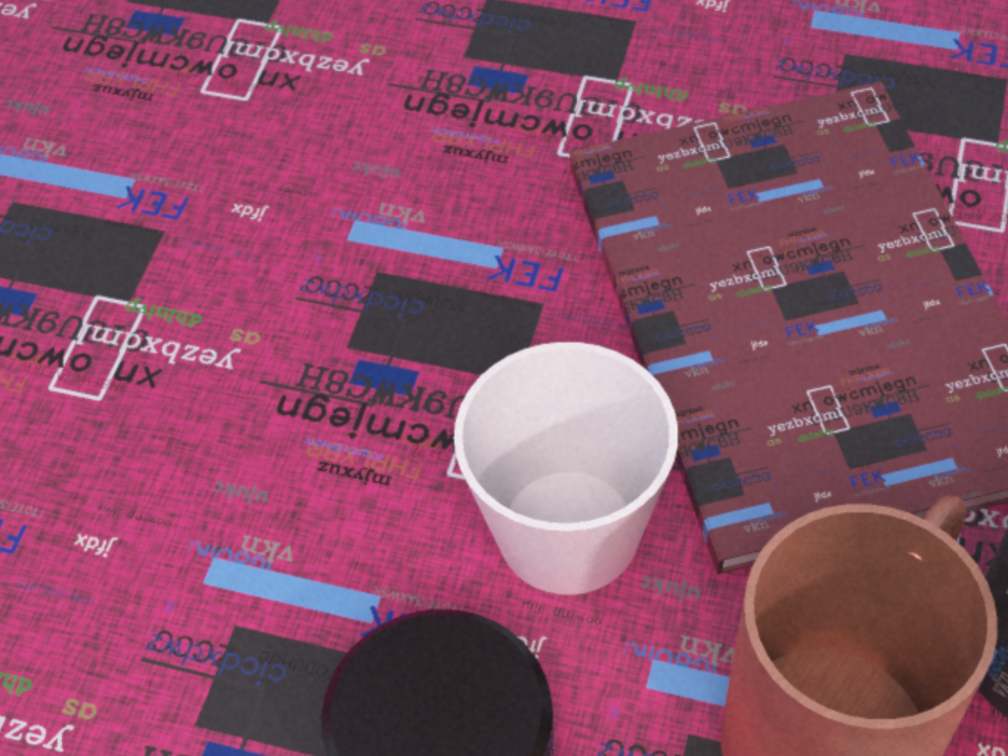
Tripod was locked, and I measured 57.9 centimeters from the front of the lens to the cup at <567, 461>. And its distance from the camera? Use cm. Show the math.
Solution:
Depth = 57.9 cm (given)
There's nothing to calculate: the depth is 57.9 cm.
